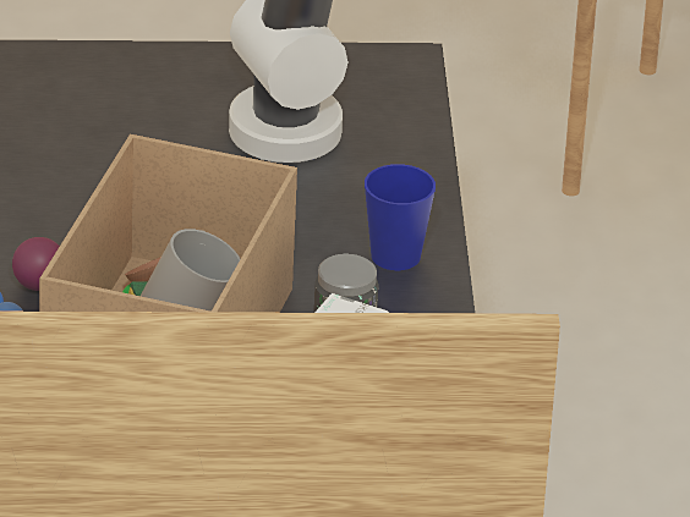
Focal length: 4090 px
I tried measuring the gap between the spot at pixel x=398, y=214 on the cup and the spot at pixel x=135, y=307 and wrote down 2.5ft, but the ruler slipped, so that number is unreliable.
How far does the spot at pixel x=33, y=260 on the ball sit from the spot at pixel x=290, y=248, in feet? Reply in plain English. It comes to 1ft.
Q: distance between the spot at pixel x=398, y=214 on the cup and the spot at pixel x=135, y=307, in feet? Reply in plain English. roughly 1.4ft
